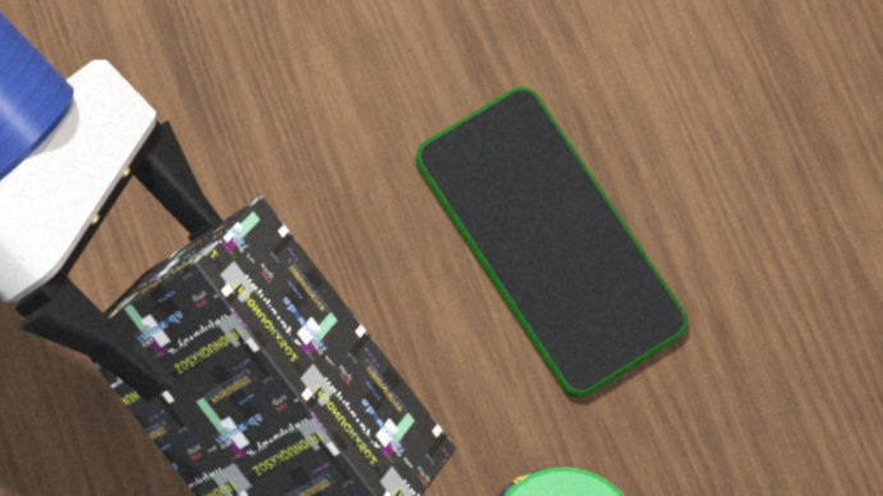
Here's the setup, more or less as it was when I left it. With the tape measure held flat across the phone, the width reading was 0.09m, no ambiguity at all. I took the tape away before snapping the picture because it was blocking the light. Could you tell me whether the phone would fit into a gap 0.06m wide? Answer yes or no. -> no
